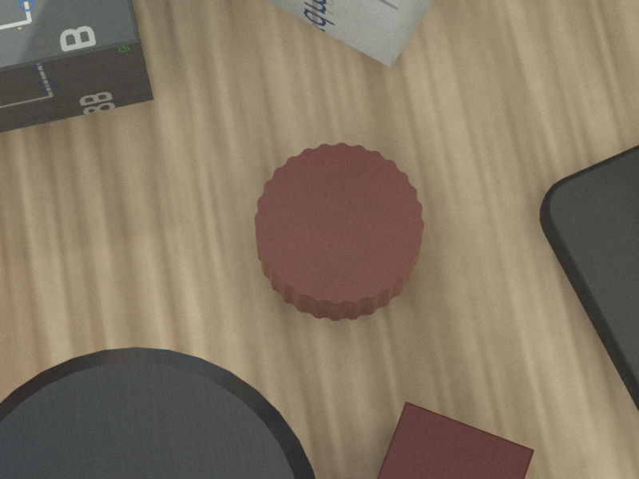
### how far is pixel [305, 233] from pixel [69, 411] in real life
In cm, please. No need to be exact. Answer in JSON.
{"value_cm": 12}

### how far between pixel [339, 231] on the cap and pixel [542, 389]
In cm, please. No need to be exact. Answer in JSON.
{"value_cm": 7}

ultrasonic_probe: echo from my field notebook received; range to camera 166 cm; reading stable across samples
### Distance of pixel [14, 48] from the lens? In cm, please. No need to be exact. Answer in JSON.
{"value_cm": 40}

